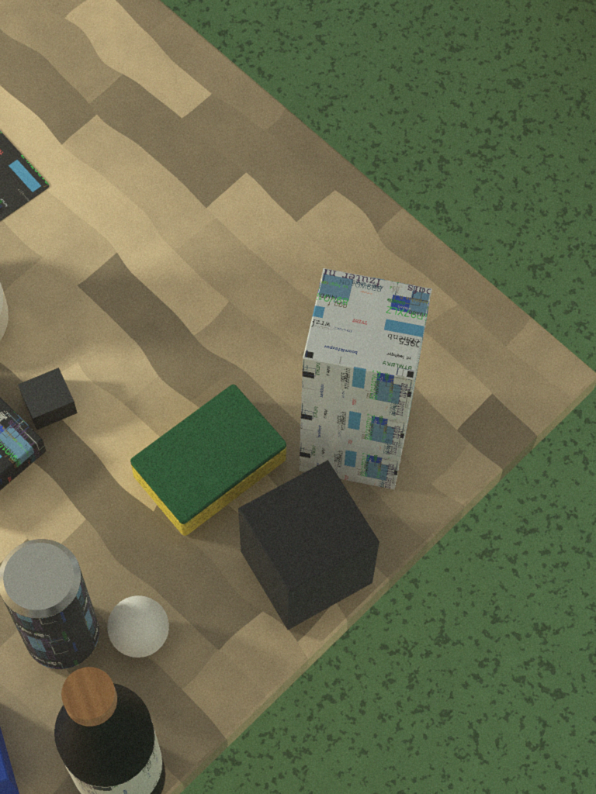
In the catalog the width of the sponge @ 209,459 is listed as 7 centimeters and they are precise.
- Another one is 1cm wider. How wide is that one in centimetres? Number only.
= 8
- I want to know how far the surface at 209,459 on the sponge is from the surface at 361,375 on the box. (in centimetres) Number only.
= 19.1
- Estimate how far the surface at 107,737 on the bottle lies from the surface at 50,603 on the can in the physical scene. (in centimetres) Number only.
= 11.9
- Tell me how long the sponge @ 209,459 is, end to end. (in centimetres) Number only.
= 10.3
